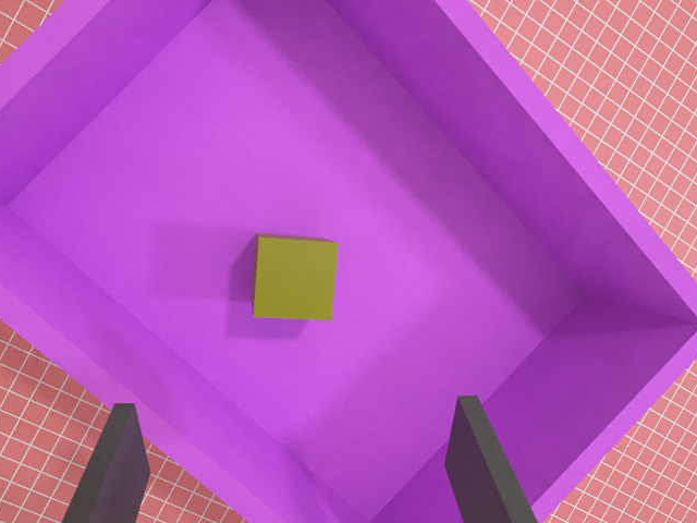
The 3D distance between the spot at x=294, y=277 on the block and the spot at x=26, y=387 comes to 0.119 m.
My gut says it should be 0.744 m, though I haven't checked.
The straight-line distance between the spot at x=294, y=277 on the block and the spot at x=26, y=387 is 0.119 m.
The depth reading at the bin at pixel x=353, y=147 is 0.197 m.
